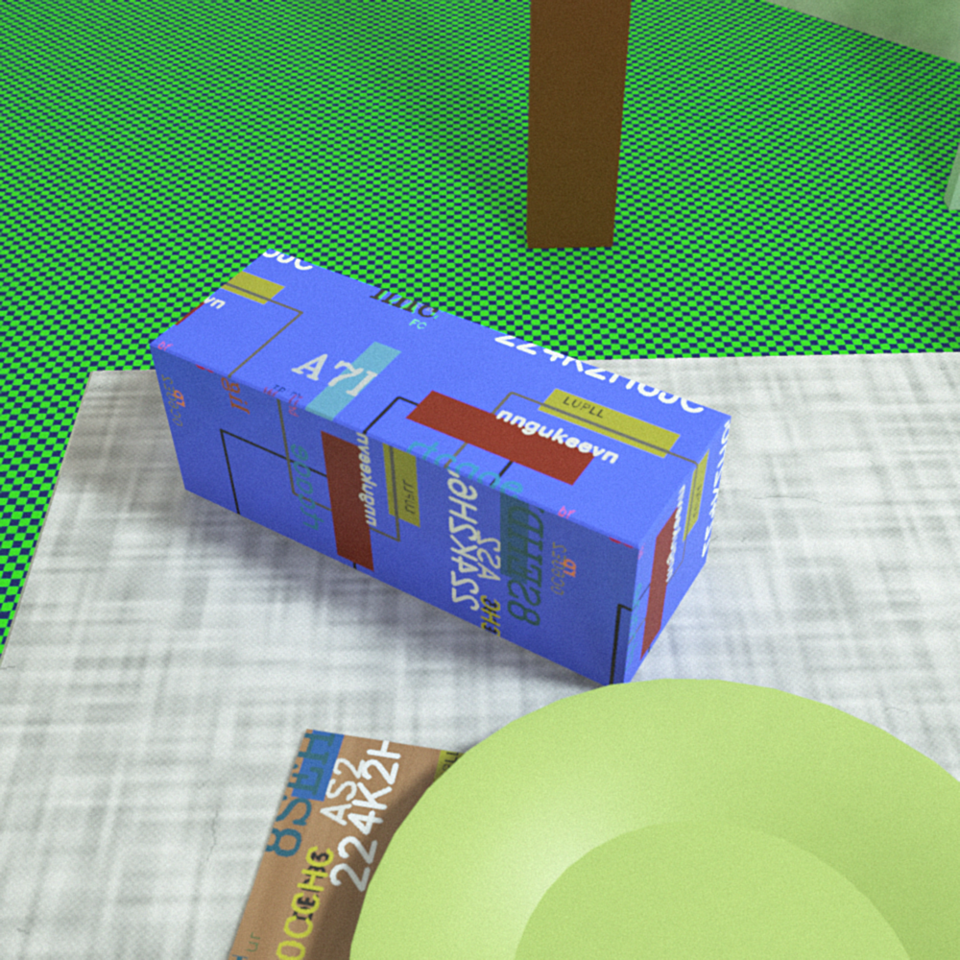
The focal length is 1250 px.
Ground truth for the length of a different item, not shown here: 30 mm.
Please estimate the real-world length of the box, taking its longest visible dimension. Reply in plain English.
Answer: The longest visible dimension of the box is 205 mm.
